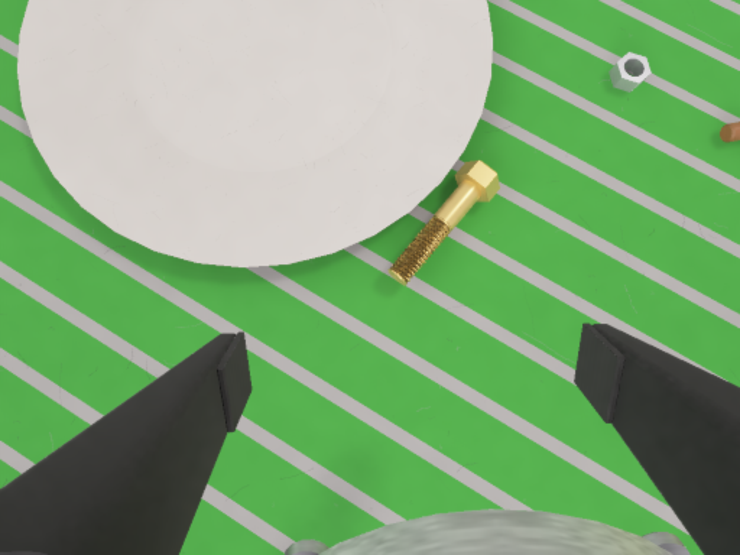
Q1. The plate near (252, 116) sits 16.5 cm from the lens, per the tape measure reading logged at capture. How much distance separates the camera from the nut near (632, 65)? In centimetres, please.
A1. ~17.1 cm

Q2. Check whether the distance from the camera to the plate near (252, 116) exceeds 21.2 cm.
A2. no

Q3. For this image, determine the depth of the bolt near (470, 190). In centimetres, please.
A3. ~15.2 cm

